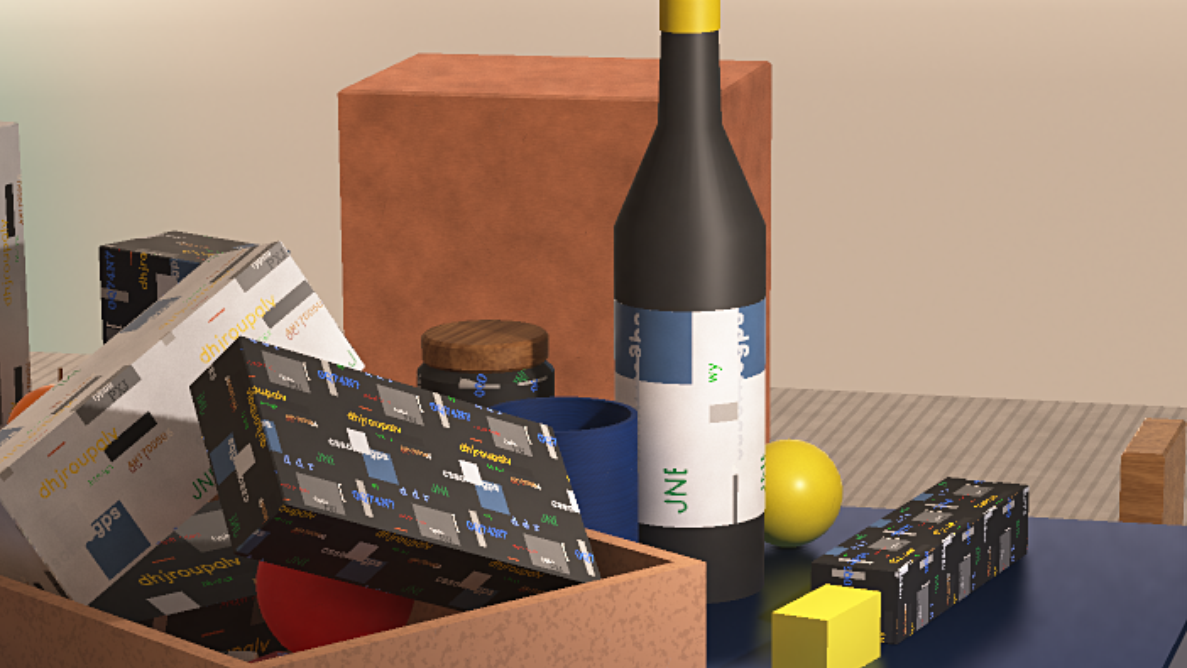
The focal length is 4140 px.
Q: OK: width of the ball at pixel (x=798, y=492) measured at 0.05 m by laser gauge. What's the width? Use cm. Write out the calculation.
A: True size = 5.0 cm, as given
So the width is 5.0 cm.
